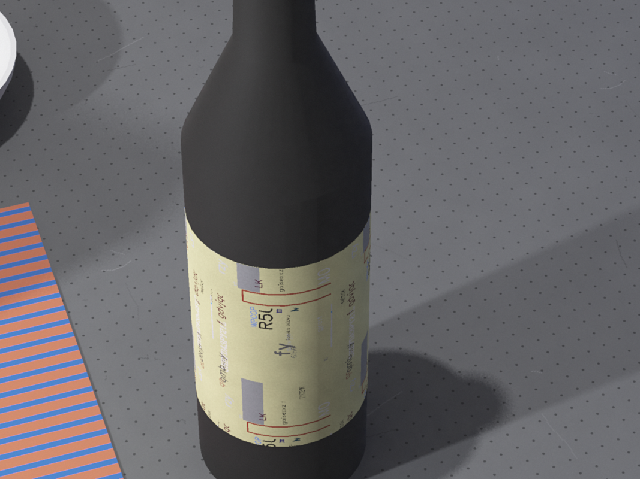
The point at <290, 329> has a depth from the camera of 0.889m.
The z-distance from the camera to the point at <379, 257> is 1.078m.
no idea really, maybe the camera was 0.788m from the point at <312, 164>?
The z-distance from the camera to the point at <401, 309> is 1.053m.
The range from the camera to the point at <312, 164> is 0.835m.
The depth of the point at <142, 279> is 1.067m.
